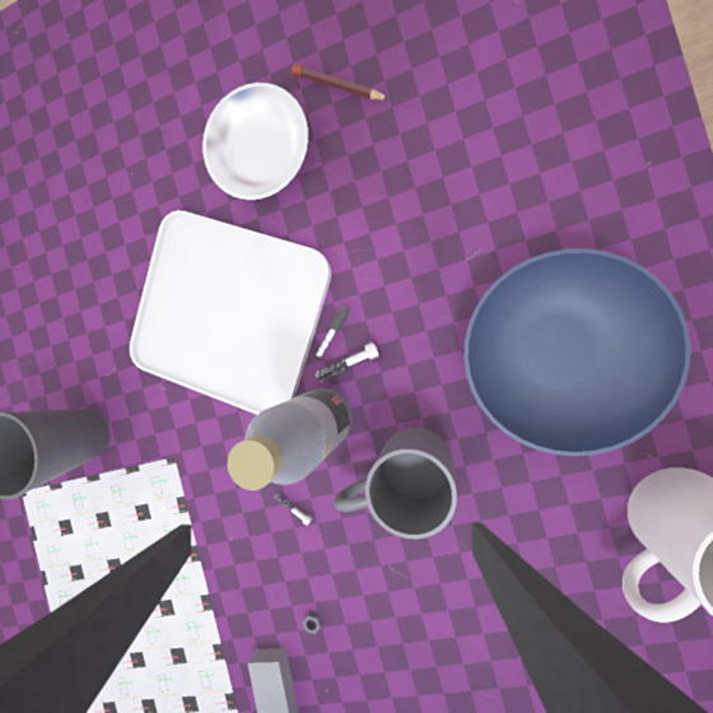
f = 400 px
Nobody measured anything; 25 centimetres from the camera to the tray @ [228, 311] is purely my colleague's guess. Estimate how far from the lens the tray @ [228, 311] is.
40 centimetres
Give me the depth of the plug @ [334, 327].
37 centimetres
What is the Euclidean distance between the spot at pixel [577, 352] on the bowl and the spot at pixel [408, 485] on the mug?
19 centimetres
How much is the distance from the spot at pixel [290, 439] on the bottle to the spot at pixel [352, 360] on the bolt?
12 centimetres
